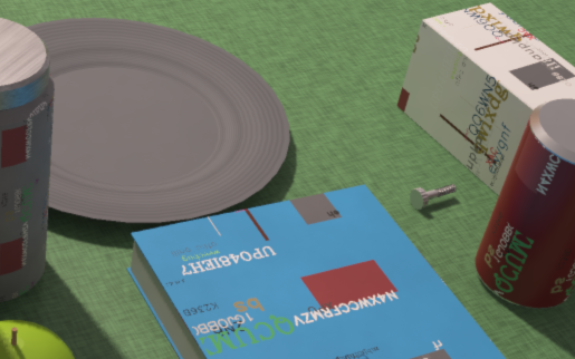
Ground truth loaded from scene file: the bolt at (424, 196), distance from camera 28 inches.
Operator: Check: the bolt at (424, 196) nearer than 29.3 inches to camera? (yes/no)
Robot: yes
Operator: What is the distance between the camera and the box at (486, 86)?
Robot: 28.7 inches
